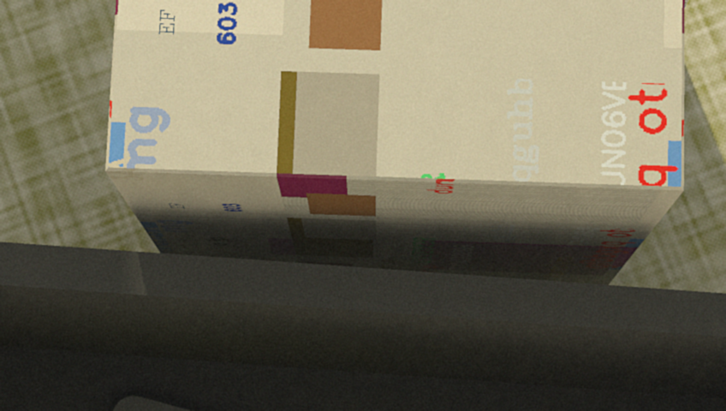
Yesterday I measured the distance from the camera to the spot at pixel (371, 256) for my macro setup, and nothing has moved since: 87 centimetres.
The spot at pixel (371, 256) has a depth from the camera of 87 centimetres.
